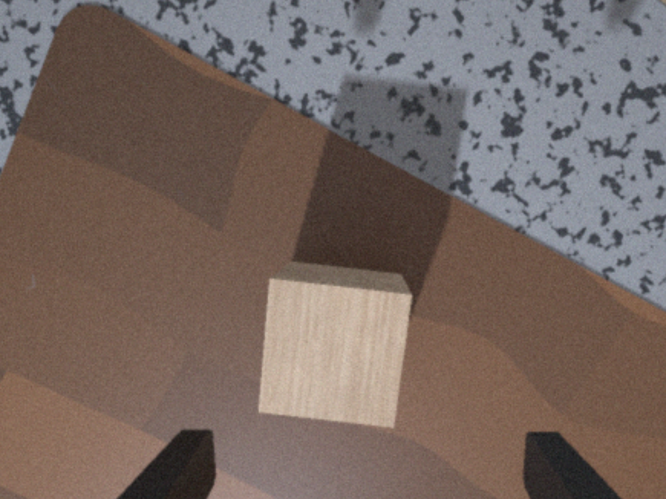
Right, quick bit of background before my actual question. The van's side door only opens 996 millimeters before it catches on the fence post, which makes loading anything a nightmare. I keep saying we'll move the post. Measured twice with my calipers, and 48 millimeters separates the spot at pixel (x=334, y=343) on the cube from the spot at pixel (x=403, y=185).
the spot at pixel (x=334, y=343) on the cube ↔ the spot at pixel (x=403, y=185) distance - 48 millimeters
